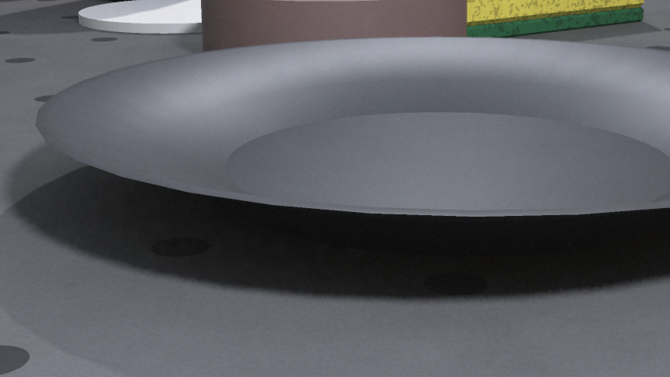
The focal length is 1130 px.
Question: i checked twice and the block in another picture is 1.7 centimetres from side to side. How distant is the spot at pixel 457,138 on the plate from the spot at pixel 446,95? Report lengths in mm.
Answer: Estimated: 35 mm.

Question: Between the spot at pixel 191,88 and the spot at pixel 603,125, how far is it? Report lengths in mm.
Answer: It's about 101 mm.

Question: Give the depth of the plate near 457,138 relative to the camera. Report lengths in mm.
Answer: 265 mm.

